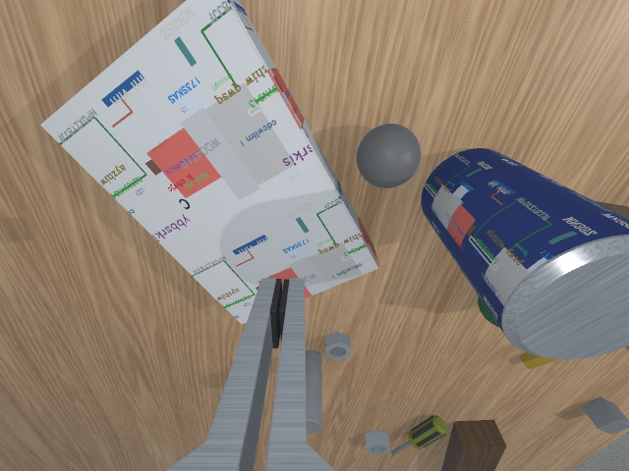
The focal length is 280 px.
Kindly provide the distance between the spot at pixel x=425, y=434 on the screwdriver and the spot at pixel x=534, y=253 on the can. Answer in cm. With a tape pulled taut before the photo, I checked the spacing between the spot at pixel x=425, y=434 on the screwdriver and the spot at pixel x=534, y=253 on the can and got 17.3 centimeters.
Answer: Straight line: 17.3 centimeters.
